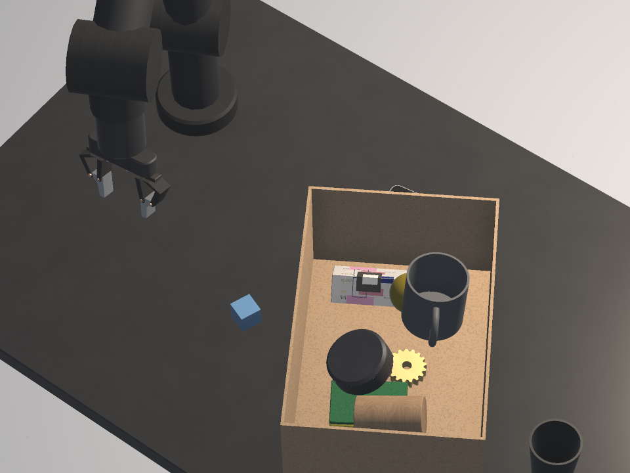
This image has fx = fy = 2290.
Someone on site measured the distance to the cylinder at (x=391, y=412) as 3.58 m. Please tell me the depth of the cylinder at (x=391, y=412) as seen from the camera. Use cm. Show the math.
Depth ≈ 358.0 cm (given)
There's nothing to calculate: the depth is 358.0 cm.
